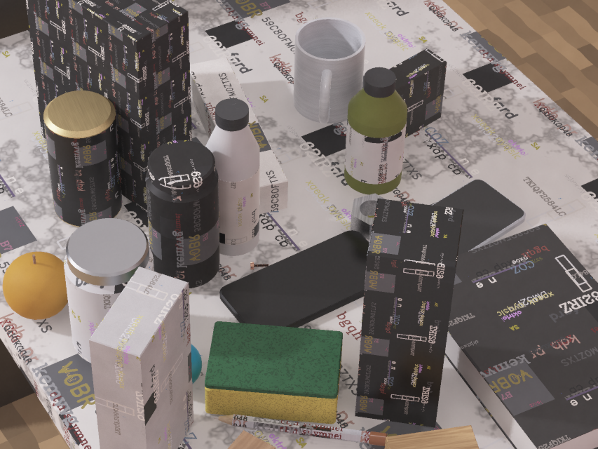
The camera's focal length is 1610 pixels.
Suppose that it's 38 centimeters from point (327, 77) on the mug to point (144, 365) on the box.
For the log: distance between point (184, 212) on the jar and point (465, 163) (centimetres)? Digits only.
27
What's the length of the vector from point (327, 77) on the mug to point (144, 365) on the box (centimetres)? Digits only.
38
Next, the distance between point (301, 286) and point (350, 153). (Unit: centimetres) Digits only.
12
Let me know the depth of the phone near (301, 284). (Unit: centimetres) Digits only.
117
